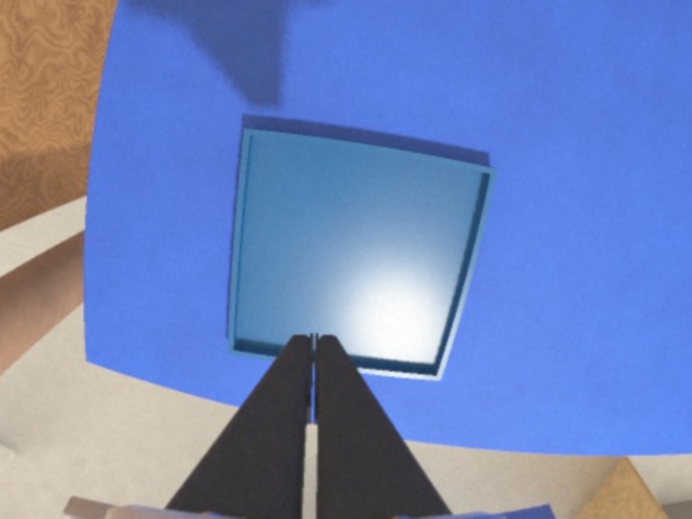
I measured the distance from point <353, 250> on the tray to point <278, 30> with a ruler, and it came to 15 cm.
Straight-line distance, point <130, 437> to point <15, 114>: 135.4 cm.
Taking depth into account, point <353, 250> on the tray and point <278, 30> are 15 cm apart.
